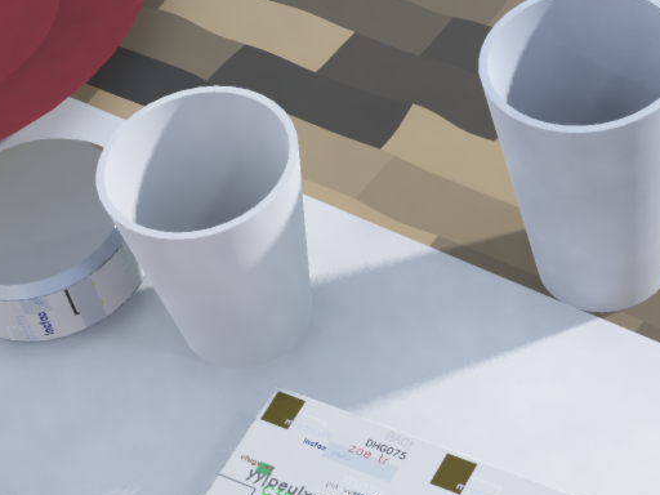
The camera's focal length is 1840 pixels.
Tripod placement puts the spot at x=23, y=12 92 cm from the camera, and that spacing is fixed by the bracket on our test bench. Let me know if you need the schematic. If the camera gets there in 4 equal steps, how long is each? 23 cm
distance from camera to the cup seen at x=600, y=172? around 66.8 cm
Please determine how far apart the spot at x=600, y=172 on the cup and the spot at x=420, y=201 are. around 14.3 cm
